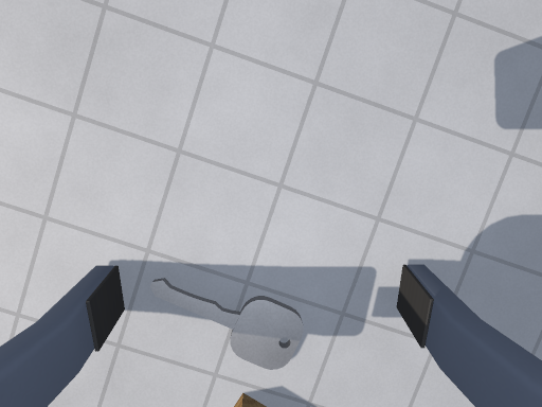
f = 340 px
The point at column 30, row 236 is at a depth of 116mm.
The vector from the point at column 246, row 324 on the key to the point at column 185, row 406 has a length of 39mm.
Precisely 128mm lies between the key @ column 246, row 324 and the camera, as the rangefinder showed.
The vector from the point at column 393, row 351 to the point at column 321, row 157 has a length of 82mm.
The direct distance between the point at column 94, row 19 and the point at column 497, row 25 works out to 144mm.
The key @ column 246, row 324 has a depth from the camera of 128mm.
